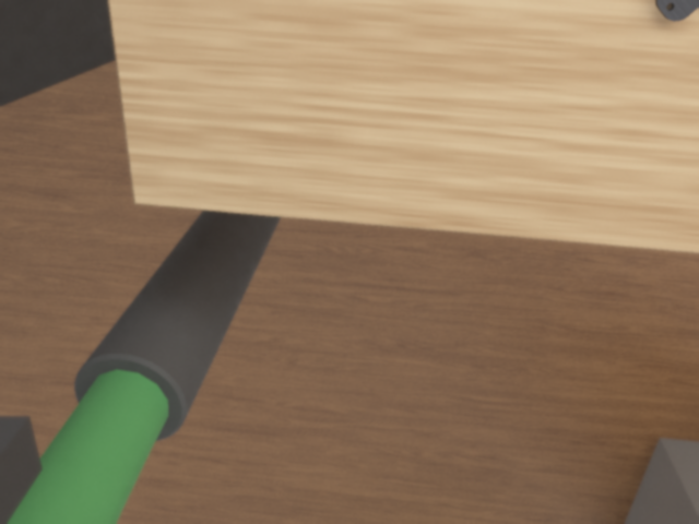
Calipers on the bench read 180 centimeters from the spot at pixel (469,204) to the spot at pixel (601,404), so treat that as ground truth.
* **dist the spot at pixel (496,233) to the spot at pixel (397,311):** 144 centimeters.
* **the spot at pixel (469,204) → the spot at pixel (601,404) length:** 180 centimeters.
